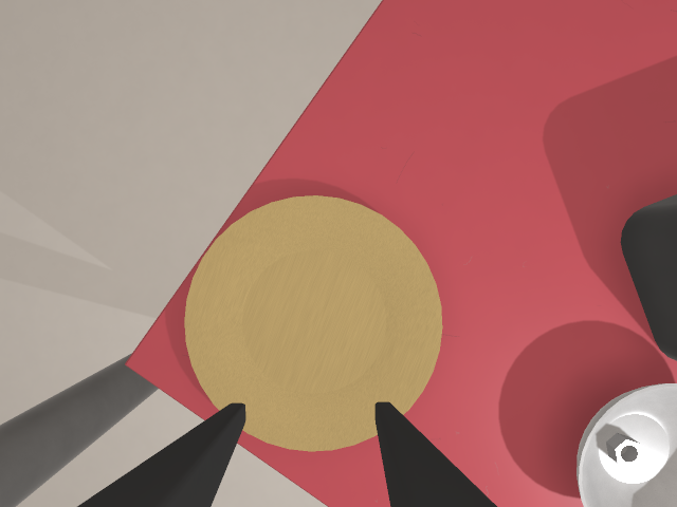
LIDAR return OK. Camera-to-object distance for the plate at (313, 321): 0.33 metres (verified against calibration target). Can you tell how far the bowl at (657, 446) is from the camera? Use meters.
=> 0.33
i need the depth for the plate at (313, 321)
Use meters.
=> 0.33
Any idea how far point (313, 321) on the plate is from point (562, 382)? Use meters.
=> 0.22
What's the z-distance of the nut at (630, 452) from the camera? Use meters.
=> 0.33
